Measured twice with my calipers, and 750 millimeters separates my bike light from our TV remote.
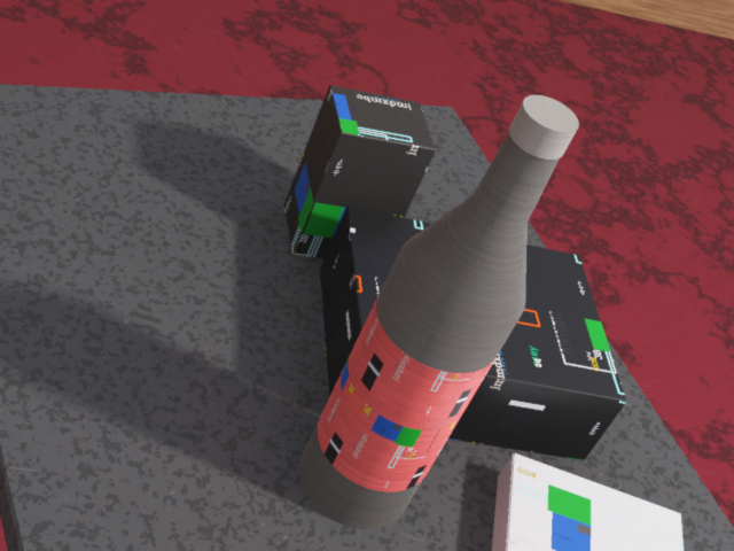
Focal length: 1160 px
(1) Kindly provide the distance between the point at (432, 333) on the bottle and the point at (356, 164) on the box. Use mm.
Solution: Close to 258 millimeters.
